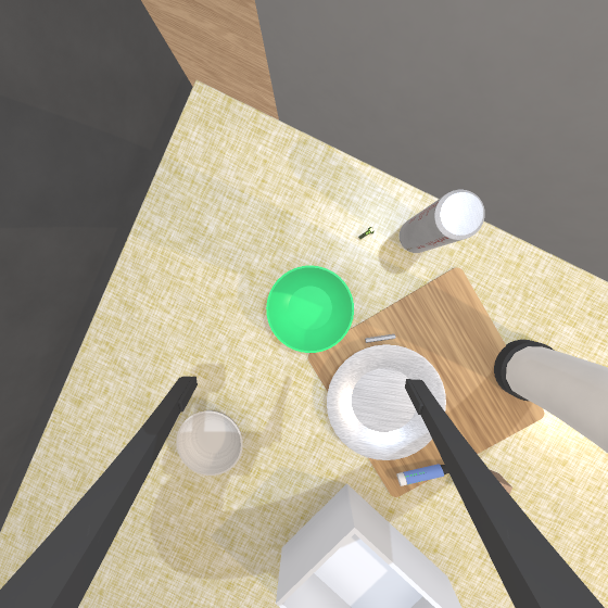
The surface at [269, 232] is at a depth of 0.44 m.
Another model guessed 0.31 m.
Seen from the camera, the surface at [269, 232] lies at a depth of 0.44 m.
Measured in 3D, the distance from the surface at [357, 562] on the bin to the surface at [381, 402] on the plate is 0.28 m.
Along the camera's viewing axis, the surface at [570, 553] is 0.46 m out.
